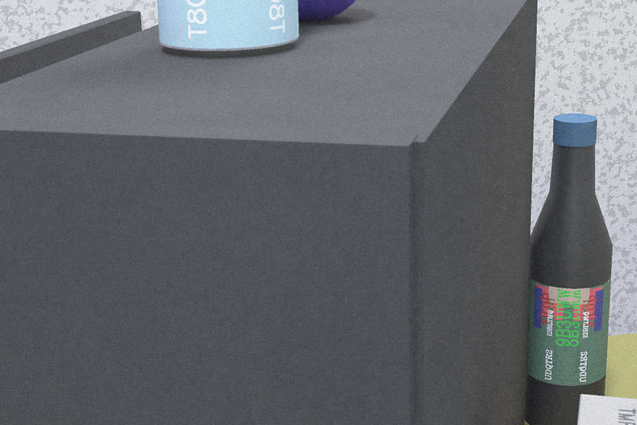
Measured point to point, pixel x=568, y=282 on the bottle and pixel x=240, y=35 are 38.5 cm apart.
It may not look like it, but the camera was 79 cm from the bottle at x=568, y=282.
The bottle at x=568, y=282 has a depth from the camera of 79 cm.
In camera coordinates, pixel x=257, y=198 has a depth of 36.7 cm.
